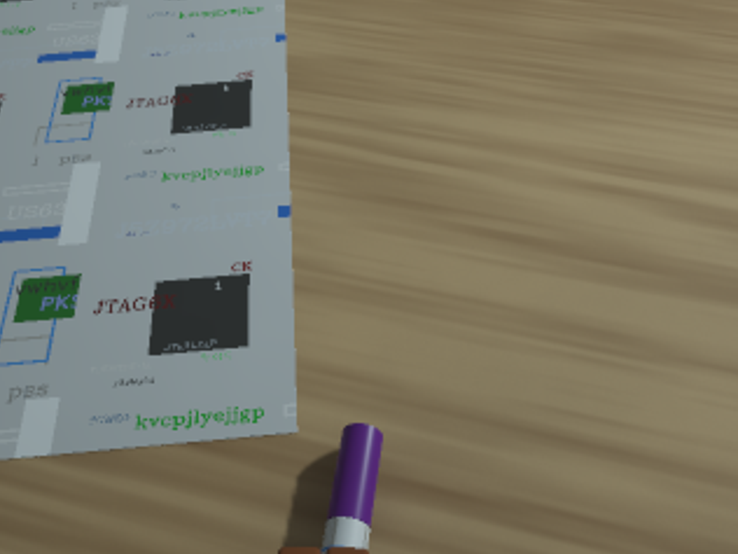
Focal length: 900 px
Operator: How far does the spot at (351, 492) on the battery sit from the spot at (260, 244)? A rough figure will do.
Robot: ~0.09 m
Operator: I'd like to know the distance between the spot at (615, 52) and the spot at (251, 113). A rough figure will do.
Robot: ~0.14 m
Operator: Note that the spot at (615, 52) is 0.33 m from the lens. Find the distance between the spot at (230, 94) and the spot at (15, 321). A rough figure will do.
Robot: ~0.11 m
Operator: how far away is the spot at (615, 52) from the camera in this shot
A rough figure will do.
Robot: 0.33 m
